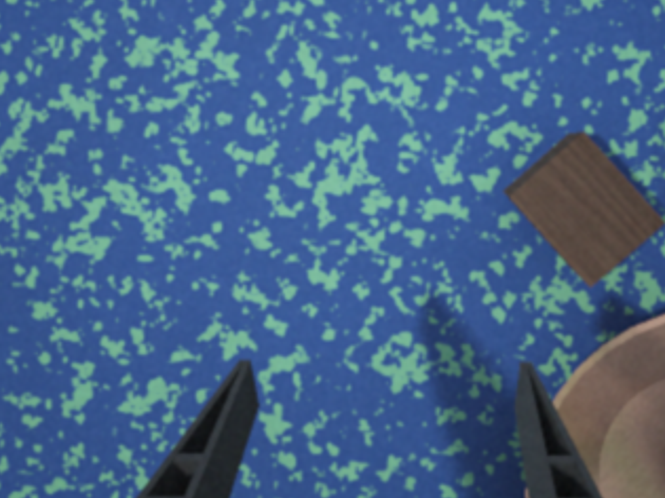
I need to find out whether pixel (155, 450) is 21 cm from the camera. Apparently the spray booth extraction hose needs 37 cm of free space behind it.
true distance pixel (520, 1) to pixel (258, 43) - 12 cm
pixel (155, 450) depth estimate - 27 cm
